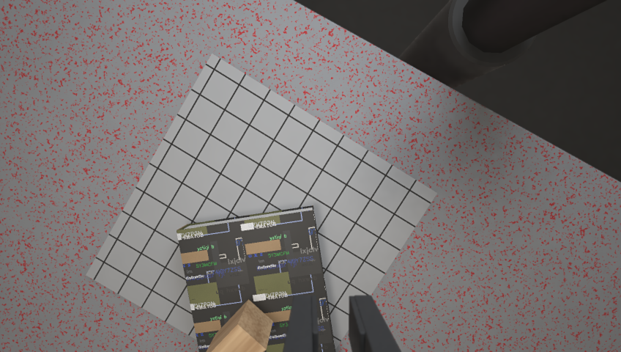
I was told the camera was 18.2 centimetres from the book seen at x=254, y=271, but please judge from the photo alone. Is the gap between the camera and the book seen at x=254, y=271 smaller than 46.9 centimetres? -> yes
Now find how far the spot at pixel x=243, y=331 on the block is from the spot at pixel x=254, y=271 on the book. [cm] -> Estimated: 6 centimetres.
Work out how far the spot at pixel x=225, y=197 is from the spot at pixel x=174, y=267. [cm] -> About 9.8 centimetres apart.
